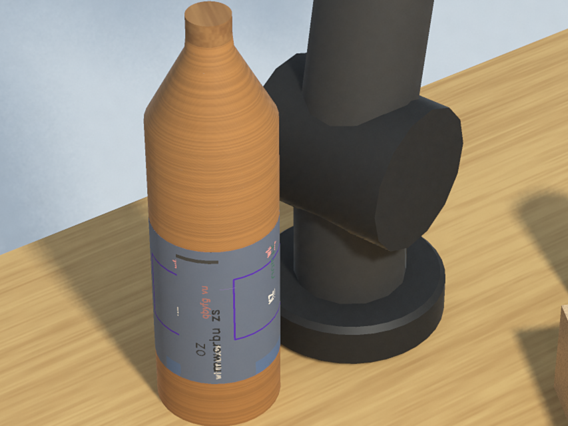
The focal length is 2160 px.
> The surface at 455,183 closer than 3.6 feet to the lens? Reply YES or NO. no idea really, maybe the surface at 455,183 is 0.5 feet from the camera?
NO
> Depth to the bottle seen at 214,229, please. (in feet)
Estimated at 4.6 feet.
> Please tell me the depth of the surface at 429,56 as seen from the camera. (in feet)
I'd estimate 10.1 feet.
